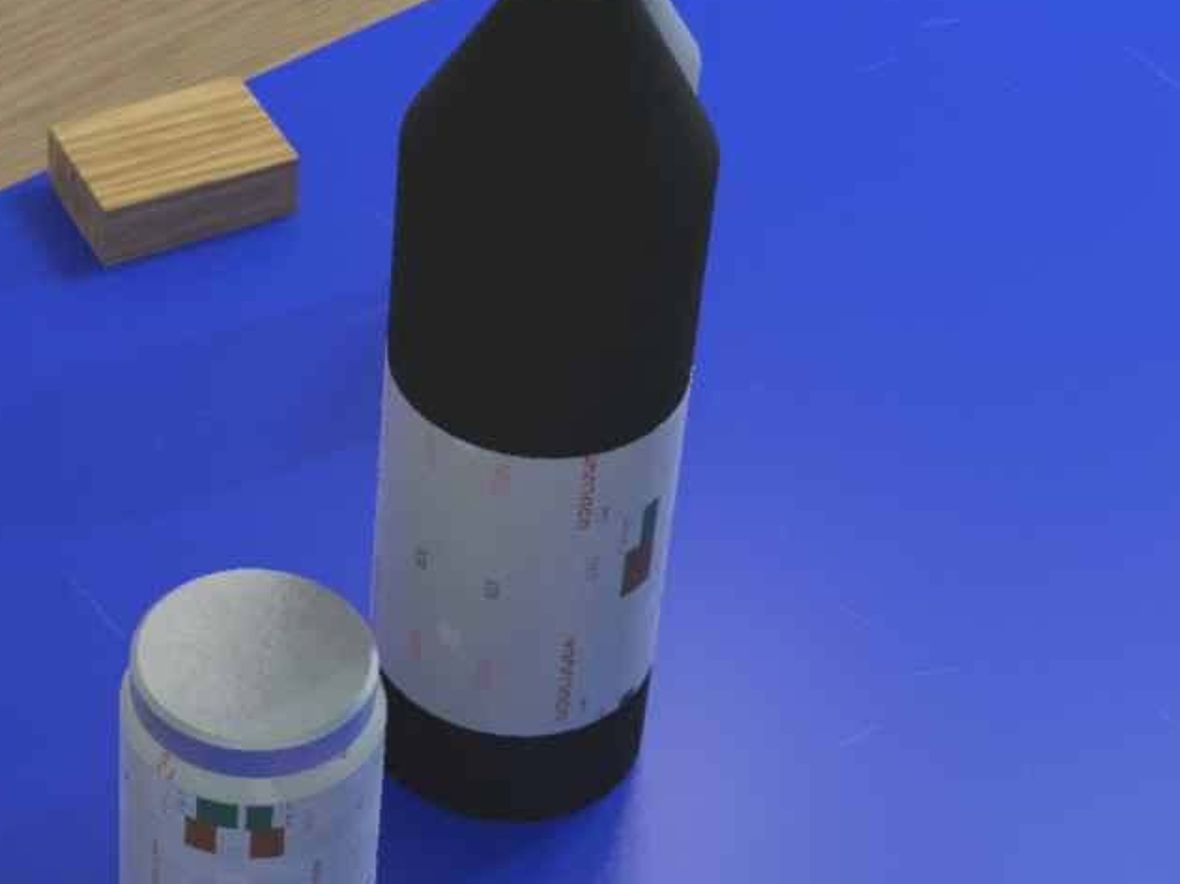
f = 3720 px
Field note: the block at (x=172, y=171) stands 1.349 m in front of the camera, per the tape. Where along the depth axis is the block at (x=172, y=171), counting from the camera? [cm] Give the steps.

Depth: about 134.9 cm (from the question)
Answer: 134.9 cm
